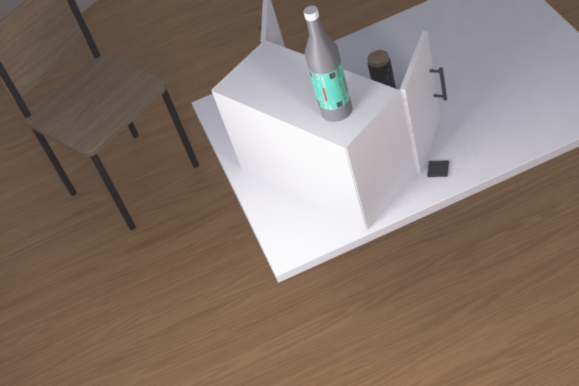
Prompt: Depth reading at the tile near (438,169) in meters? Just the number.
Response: 2.49

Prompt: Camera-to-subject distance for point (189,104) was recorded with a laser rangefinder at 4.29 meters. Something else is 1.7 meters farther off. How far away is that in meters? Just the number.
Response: 5.99

